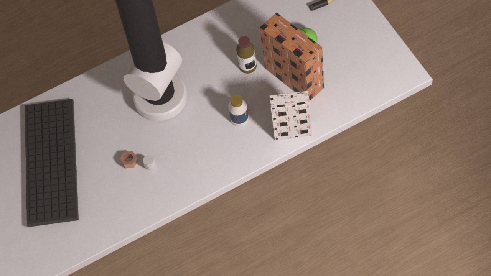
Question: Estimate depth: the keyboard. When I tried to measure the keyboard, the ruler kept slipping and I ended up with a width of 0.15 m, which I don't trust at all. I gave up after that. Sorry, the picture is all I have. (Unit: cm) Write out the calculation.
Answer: Physical span ≈ 13.1 cm
Opposite edges: (25, 163), (76, 161)
Span in the image = √((76 - 25)² + (163 - 161)²) = 51 px
Focal length ≈ 1180 px
Distance = focal length · physical span / span in the image = 1180 · 13.1 / 51 = 303.1 cm
